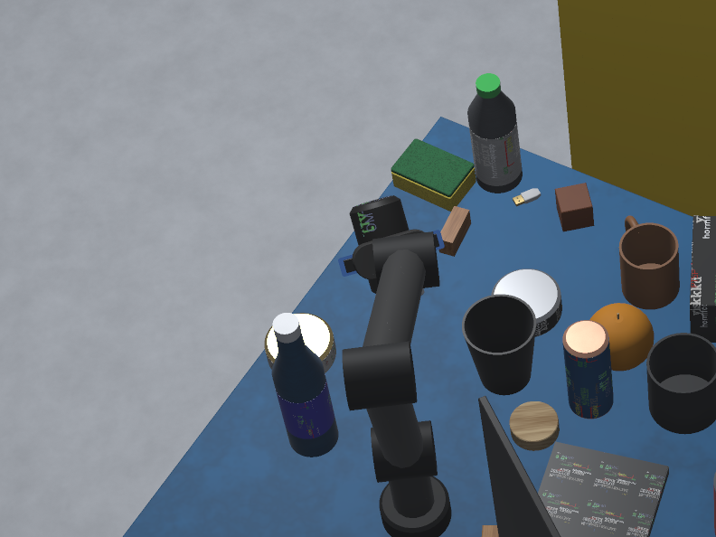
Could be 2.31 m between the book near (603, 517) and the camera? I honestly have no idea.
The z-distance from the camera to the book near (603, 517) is 2.81 m.
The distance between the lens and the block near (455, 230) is 3.07 m.
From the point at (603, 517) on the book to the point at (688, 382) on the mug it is 0.22 m.
